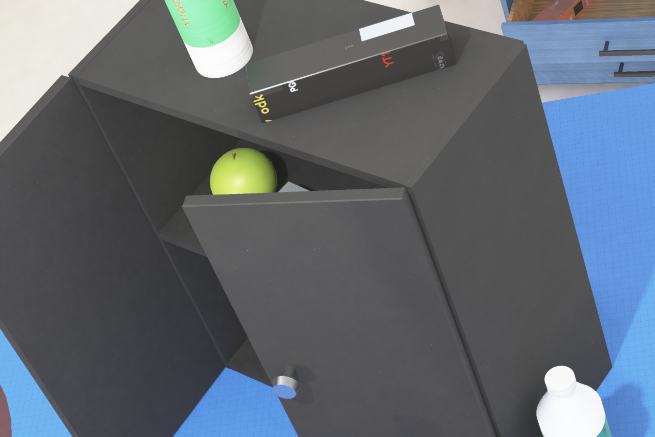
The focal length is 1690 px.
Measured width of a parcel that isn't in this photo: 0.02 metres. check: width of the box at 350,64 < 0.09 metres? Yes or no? yes
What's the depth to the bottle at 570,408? about 1.69 metres
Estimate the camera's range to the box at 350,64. about 1.54 metres
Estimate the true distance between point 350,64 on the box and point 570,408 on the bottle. about 0.42 metres
